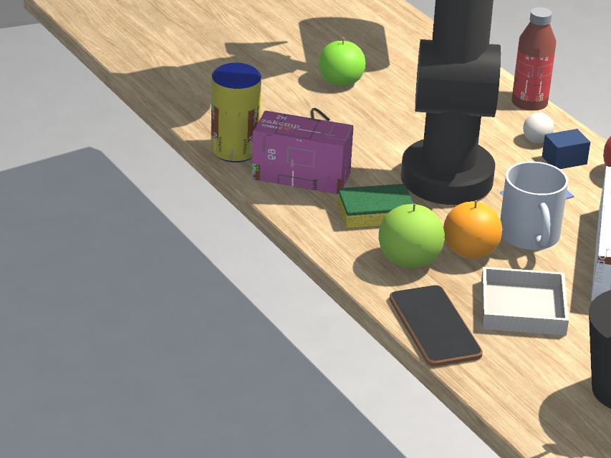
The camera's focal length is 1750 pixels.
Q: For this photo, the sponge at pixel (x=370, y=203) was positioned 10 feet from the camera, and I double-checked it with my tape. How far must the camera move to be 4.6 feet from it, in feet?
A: 5.4
